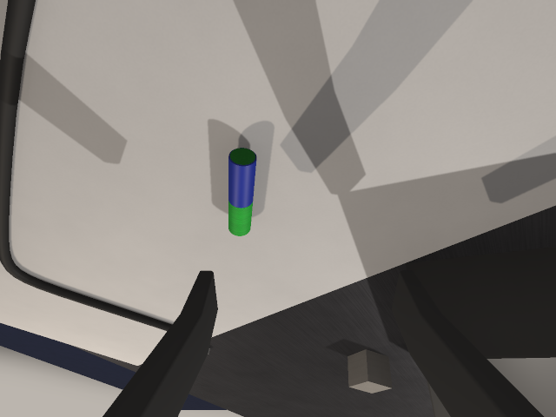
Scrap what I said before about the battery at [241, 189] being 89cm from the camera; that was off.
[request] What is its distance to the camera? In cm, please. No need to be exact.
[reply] I'd estimate 13cm.
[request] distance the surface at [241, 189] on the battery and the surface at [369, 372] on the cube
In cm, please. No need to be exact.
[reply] Close to 21cm.
